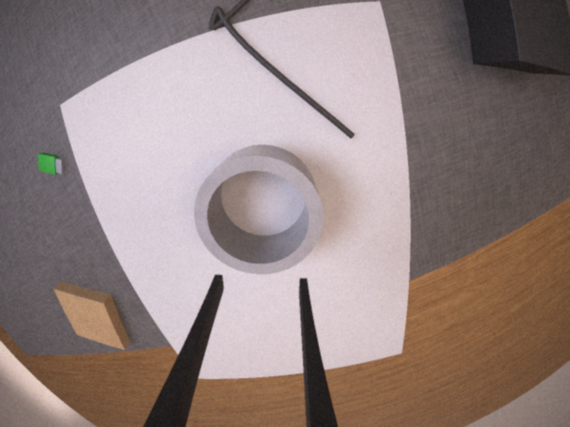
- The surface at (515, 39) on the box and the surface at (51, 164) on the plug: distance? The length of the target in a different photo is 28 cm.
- Taking depth into account, the surface at (515, 39) on the box and the surface at (51, 164) on the plug are 45 cm apart.
